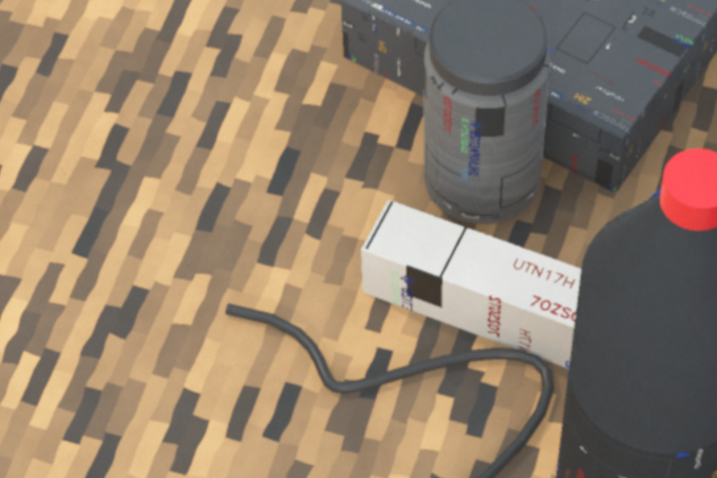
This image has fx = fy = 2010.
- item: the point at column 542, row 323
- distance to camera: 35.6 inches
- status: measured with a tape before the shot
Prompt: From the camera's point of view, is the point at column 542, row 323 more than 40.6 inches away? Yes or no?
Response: no

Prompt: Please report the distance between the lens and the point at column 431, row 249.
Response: about 36.2 inches

